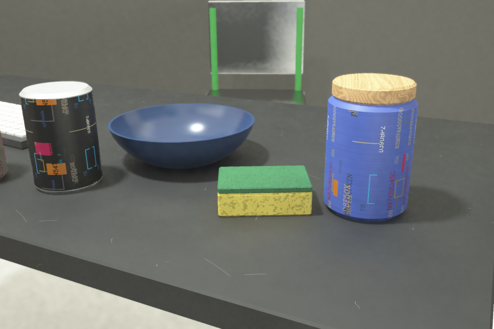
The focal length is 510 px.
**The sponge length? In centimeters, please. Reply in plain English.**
Probably 9 cm.

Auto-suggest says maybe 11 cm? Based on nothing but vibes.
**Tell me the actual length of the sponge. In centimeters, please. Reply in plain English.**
Approximately 9 cm.

